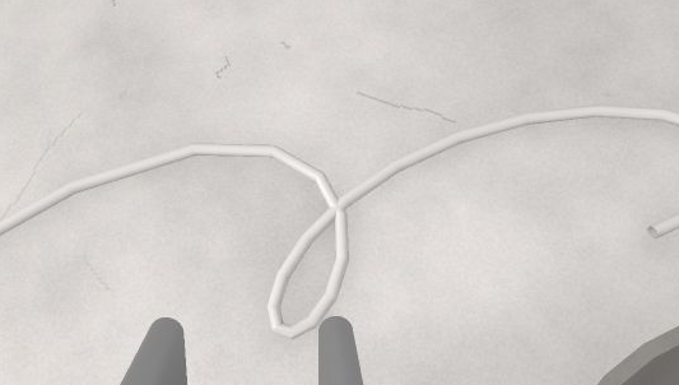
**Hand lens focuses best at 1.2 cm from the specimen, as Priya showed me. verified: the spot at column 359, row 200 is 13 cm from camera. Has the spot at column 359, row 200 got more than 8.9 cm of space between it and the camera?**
Yes

